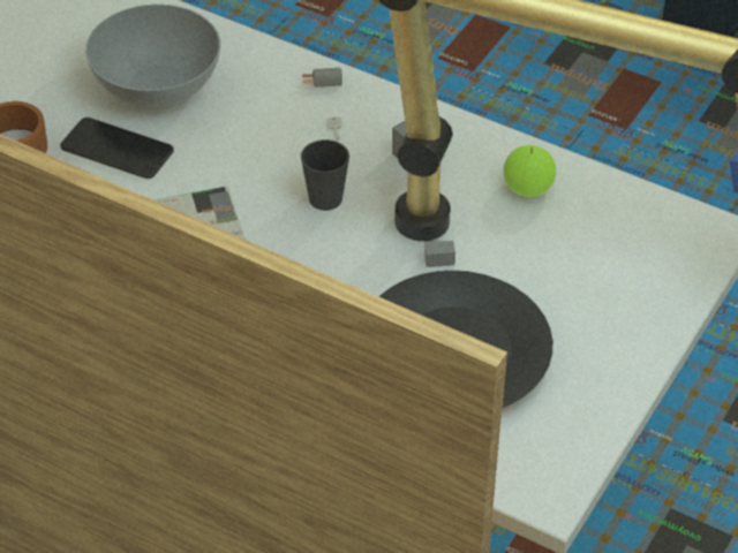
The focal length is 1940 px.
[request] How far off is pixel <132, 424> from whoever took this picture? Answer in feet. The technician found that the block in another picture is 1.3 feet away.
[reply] 6.8 feet
